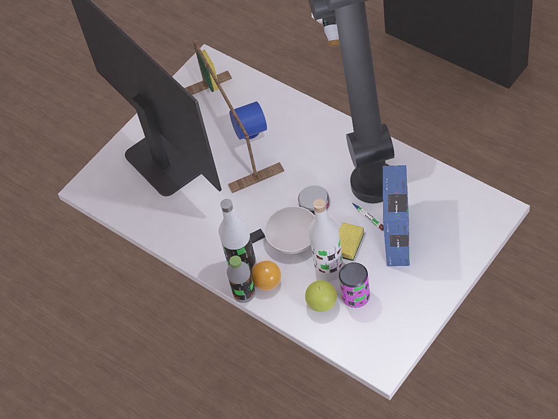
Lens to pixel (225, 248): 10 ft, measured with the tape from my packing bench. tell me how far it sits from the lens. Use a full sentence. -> The z-distance from the camera to pixel (225, 248) is 10 ft.
